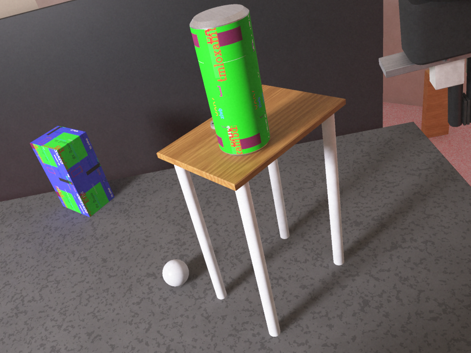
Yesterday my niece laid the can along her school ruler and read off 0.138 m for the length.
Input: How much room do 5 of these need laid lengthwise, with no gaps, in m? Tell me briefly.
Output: Going by the figure you gave, it's 0.69 m.
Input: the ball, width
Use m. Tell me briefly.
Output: 0.038 m wide.
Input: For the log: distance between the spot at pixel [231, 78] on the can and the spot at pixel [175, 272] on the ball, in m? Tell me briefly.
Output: It comes to 0.341 m.
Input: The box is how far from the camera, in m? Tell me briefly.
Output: Depth: 0.79 m.
